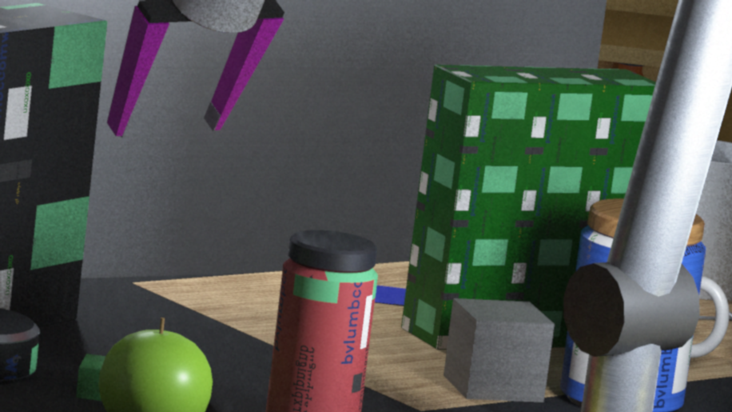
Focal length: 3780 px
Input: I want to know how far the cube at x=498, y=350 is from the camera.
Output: The cube at x=498, y=350 is at a depth of 265 cm.
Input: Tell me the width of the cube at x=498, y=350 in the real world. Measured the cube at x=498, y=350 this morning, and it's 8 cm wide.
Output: The width of the cube at x=498, y=350 is 8 cm.
